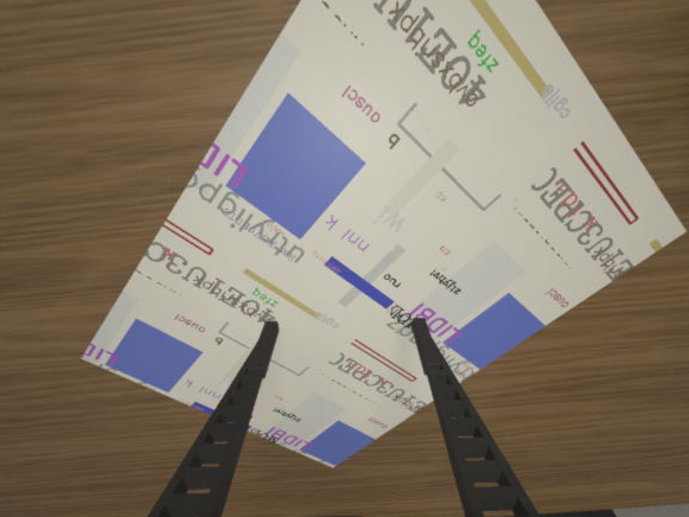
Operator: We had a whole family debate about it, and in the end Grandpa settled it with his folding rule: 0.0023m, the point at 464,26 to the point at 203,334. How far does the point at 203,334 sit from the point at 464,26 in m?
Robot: I think there's been a mix-up: it looks like 0.206m, not 0.0023m.
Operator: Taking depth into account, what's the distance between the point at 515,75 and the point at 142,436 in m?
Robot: 0.337m
